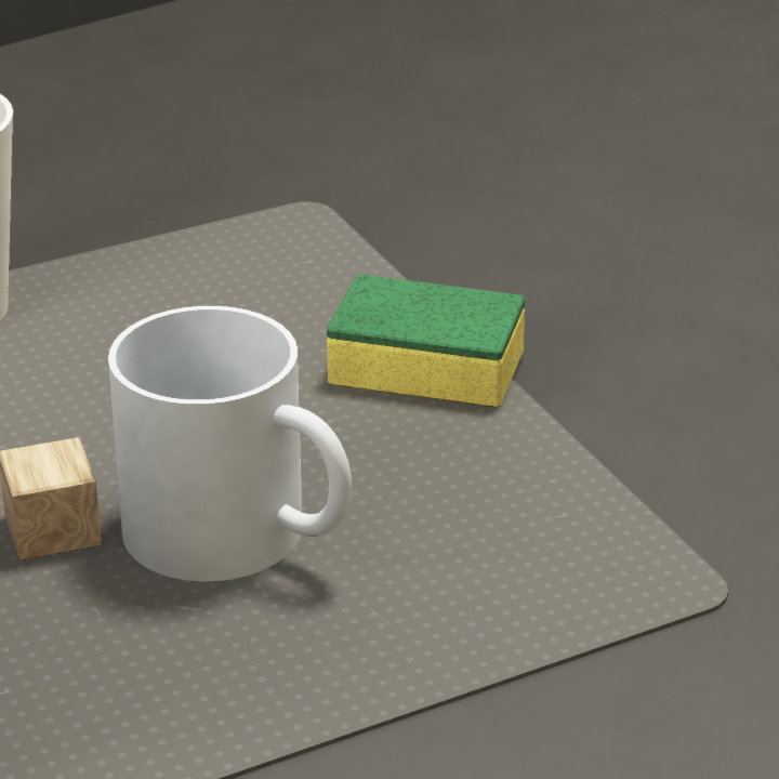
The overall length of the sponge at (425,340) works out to 10 centimetres.
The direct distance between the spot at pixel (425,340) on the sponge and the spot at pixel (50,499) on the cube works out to 22 centimetres.
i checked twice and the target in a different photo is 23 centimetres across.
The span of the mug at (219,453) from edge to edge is 10 centimetres.
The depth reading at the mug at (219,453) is 106 centimetres.
